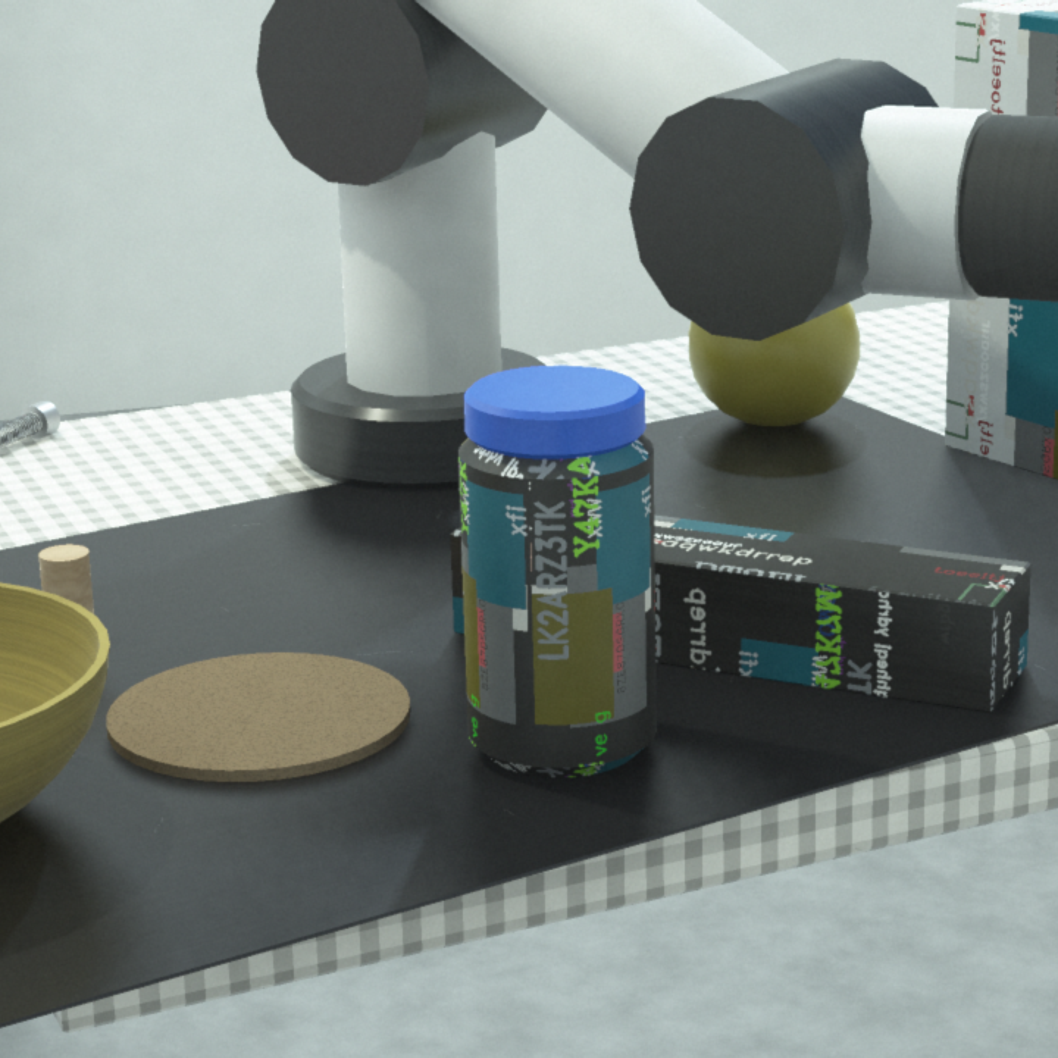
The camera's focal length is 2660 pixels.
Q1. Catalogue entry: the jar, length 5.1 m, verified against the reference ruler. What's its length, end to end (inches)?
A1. About 5.1in, going by the photo. Is 5.1 m a typo?

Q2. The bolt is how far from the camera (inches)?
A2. Roughly 47in.

